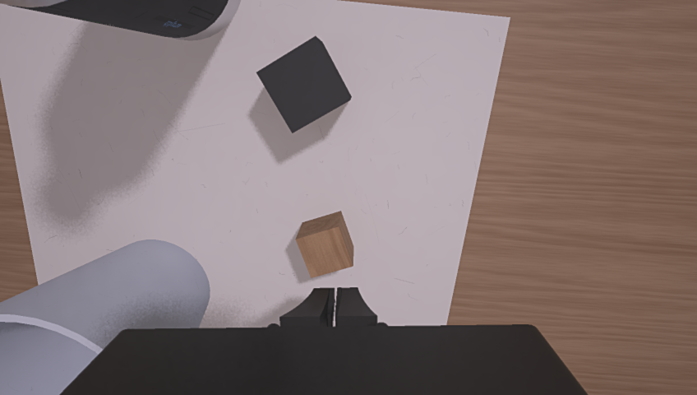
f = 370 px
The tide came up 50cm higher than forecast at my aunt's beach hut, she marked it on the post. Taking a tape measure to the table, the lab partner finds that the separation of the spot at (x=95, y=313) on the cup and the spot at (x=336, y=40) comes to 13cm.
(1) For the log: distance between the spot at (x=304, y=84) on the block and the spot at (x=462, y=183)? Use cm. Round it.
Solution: 8cm
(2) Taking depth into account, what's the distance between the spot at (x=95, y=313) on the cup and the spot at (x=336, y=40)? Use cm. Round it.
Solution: 13cm
